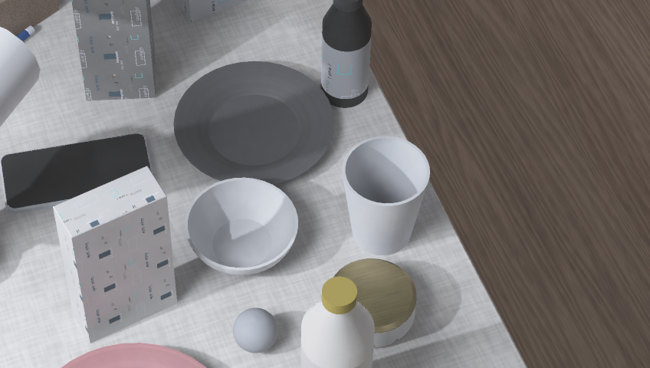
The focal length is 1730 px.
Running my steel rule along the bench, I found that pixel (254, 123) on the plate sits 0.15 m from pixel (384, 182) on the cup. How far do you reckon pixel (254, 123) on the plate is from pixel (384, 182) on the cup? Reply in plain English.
Based on your figure, 0.15 m.
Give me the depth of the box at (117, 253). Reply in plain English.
1.37 m from the camera.
